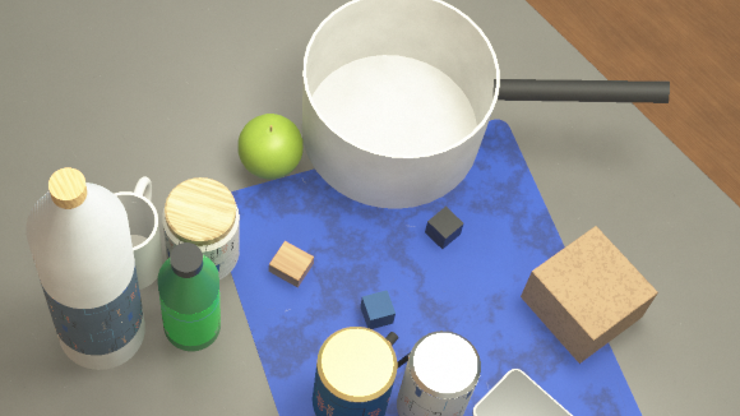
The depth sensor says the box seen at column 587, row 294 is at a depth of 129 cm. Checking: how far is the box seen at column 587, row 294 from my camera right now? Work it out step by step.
Depth = 129.0 cm (as stated)
So the depth is 129.0 cm.
